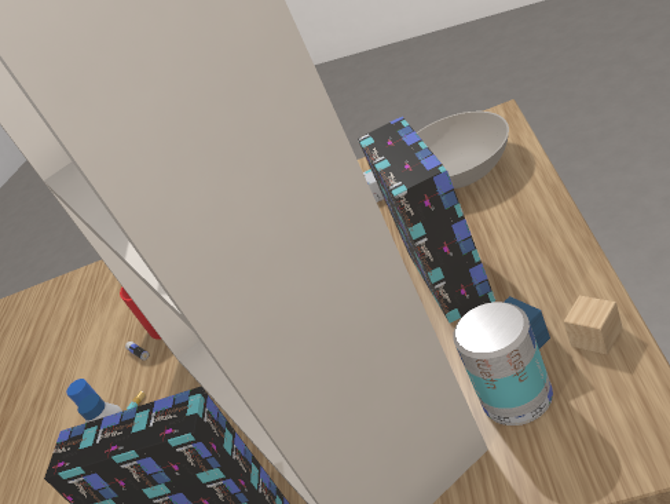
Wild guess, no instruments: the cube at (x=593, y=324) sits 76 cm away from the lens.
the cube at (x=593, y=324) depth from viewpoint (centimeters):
76.6
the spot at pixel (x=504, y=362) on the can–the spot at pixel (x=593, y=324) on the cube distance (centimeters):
12.9
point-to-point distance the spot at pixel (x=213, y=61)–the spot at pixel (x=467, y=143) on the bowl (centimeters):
76.7
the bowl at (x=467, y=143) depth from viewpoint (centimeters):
117.5
